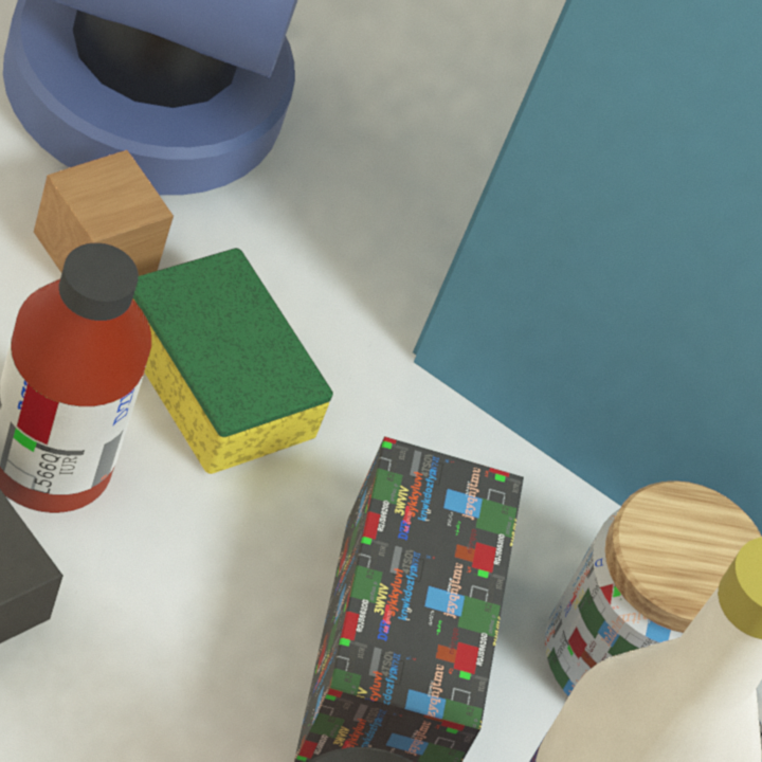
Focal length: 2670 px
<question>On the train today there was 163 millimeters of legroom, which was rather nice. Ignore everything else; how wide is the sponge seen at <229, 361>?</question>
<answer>Close to 67 millimeters.</answer>
